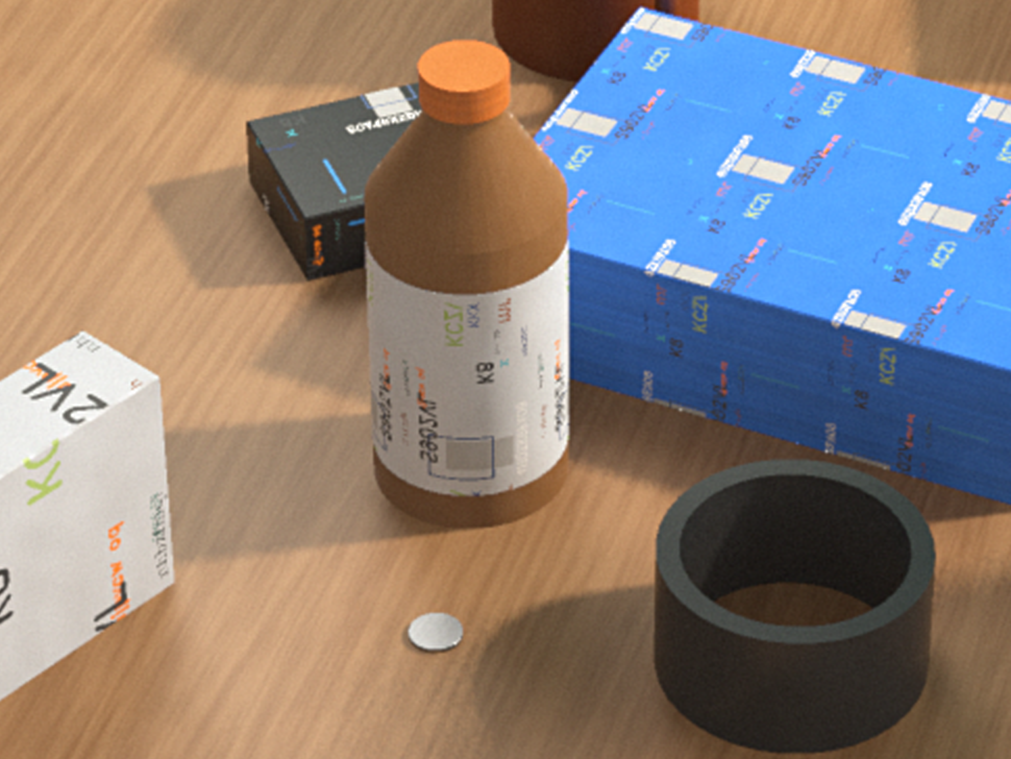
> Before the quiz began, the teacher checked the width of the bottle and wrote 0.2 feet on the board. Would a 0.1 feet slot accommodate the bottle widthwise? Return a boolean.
false
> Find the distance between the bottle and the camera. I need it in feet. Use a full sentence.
The depth of the bottle is 4.2 feet.
